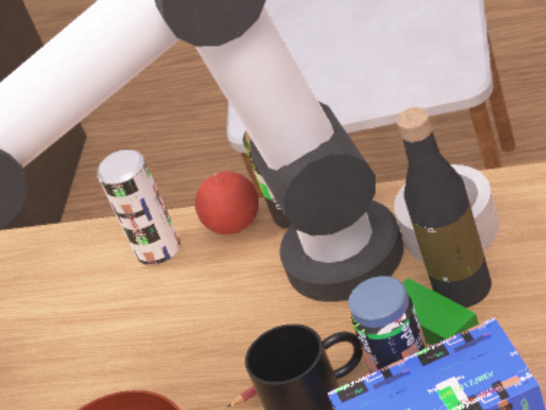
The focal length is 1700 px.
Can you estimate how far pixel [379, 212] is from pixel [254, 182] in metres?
Approximately 1.04 m
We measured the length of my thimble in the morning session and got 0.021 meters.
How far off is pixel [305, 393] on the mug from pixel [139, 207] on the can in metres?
Approximately 0.33 m
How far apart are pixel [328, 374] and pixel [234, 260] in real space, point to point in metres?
Approximately 0.27 m
